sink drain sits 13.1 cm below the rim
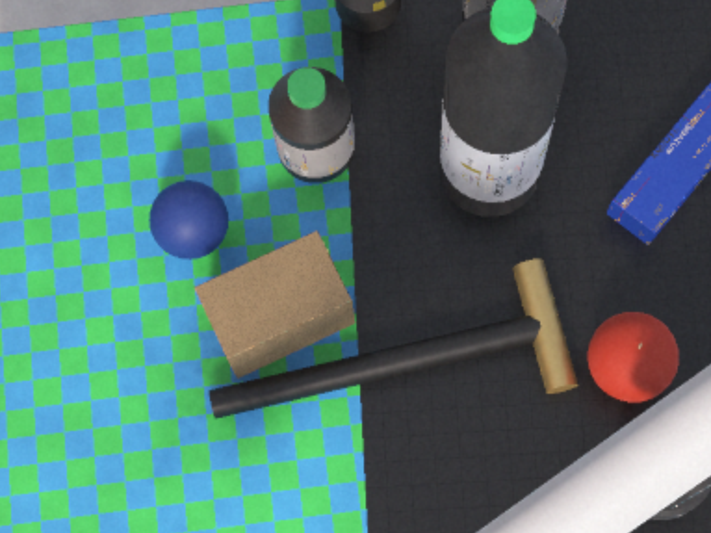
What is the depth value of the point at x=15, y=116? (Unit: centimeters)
135 cm
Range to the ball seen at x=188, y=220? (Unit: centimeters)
125 cm
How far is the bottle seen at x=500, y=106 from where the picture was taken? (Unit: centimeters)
107.9 cm
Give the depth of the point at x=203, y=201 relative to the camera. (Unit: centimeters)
125.6 cm
